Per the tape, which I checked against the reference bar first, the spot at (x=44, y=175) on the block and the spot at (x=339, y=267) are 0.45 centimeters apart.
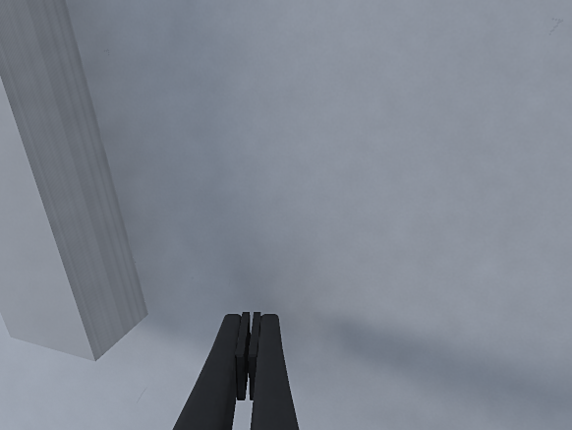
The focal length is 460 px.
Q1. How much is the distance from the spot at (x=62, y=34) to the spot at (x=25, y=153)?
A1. Roughly 3.6 centimeters.

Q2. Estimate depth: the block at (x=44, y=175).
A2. Roughly 13.1 centimeters.

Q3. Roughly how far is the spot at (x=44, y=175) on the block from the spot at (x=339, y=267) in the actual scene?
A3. That 0.45 centimeters doesn't fit this picture. I'd estimate 8.7 centimeters.

